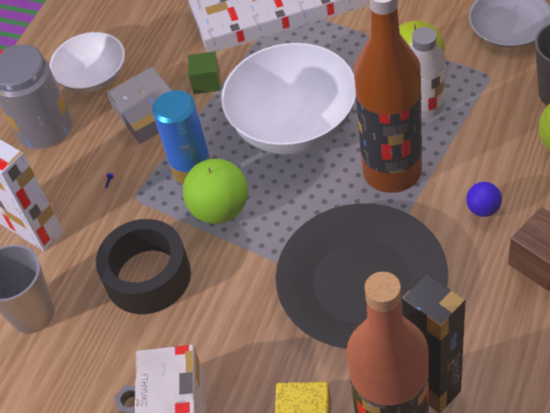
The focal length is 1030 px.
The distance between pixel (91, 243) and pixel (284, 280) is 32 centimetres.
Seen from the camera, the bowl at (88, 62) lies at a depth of 182.5 centimetres.
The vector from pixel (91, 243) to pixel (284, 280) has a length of 32 centimetres.
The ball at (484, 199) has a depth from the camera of 149.9 centimetres.
